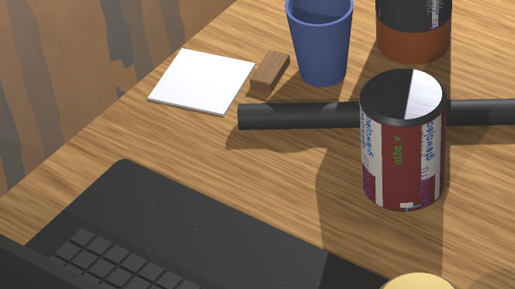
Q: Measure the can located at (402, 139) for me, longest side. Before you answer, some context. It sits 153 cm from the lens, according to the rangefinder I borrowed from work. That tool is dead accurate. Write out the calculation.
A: Depth = 153.0 cm (from the question)
Endpoints: (403, 68), (403, 211)
Span in the image = 211 - 68 = 143 px
Focal length: about 1300 px
Real span = depth * span in the image / focal length = 153.0 * 143 / 1300 = 16.8 cm
